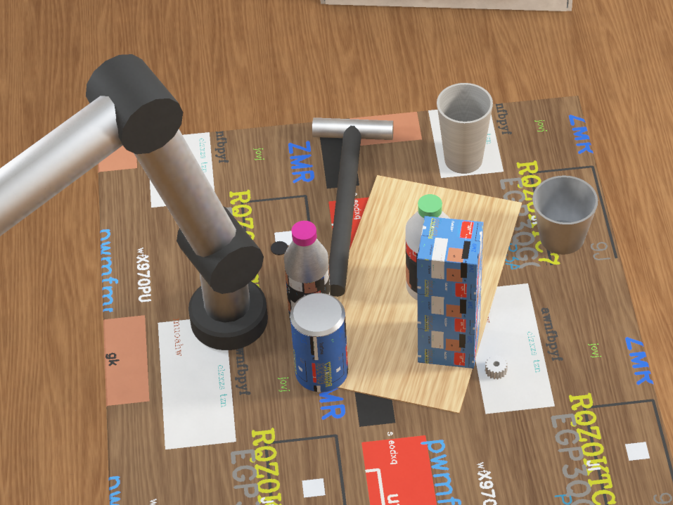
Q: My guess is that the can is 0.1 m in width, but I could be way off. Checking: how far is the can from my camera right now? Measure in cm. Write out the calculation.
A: Physical span ≈ 6.4 cm
Edge pixels: (292, 344), (346, 341)
Span in pixels = √((346 − 292)² + (344 − 341)²) = 54 px
Focal length ≈ 1910 px
Depth = focal length × physical span ÷ span in pixels = 1910 × 6.4 ÷ 54 = 226.4 cm
